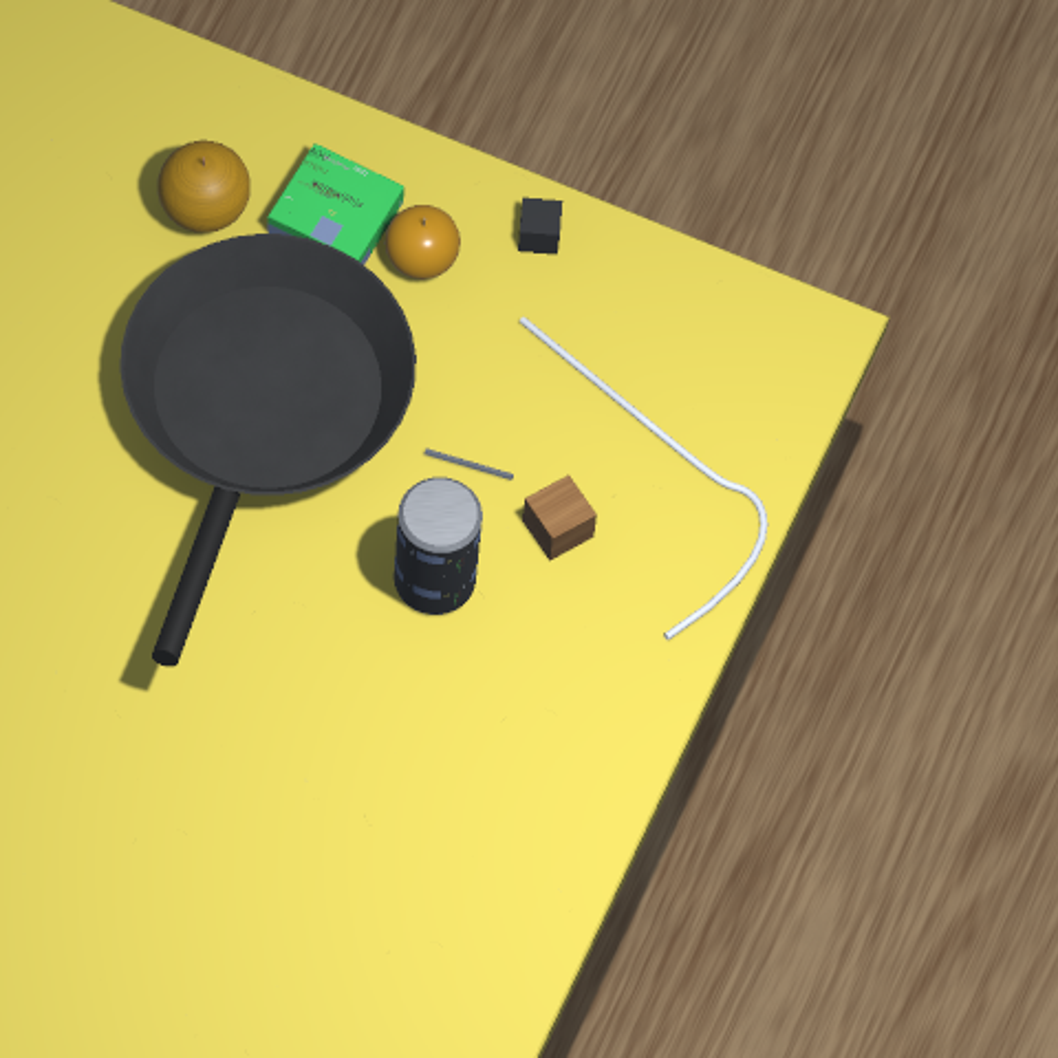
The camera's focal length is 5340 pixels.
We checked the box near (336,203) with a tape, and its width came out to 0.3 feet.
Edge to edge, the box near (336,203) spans 0.3 feet.
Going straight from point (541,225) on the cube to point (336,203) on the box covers 0.6 feet.
